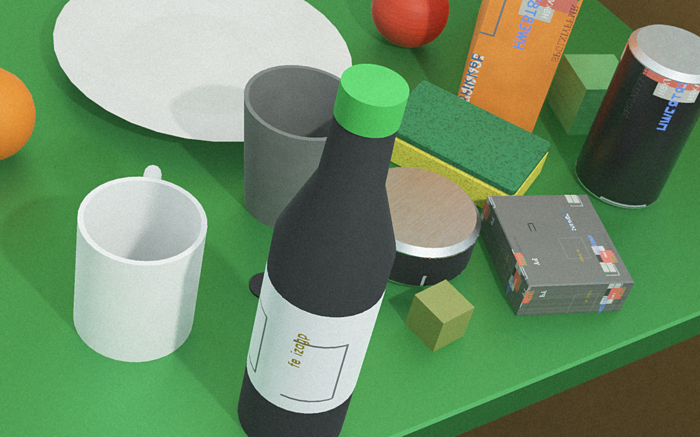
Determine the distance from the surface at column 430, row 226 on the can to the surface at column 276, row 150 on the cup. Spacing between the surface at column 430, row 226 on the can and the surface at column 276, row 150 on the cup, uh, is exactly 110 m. It looks closer to 111 mm, so I'd double-check that 110 m.
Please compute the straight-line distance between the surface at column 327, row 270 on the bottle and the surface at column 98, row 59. 374 mm
